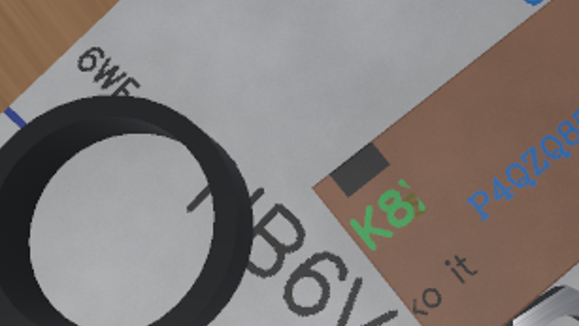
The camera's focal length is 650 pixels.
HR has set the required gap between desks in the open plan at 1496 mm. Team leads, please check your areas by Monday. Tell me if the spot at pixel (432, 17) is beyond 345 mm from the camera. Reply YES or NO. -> NO
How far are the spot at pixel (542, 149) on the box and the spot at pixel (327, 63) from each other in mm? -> 92
